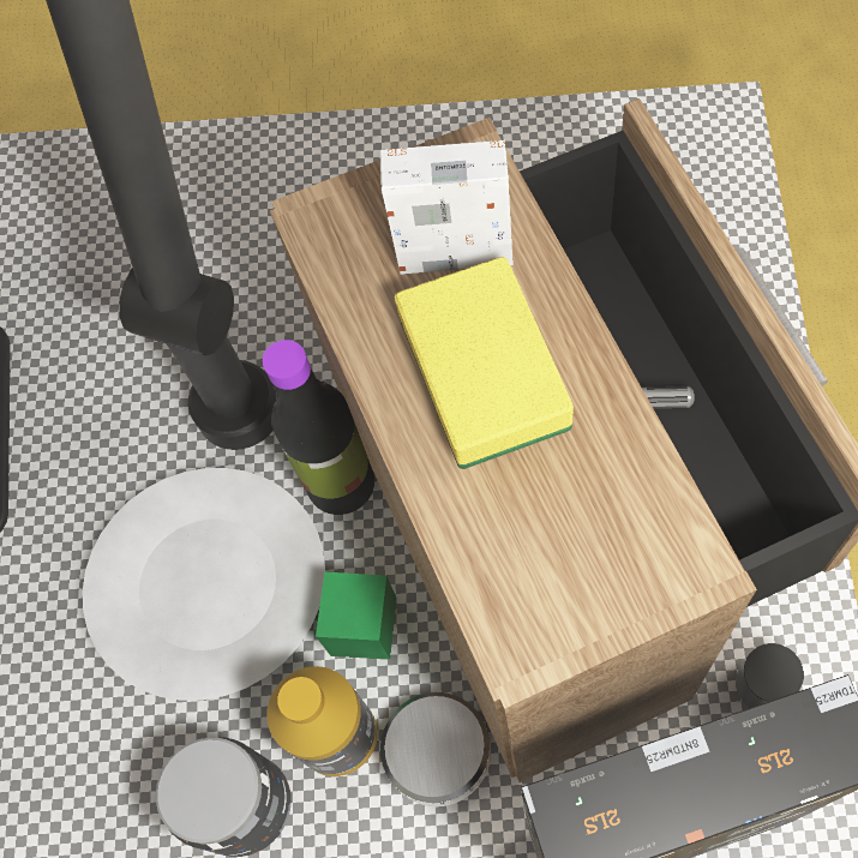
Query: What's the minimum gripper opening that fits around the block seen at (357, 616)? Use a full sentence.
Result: The physical width of the block seen at (357, 616) comes out to 5.8 cm.
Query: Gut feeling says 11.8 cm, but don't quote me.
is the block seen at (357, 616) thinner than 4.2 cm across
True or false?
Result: False
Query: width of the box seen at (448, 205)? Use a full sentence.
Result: The true width of the box seen at (448, 205) is 7 cm.
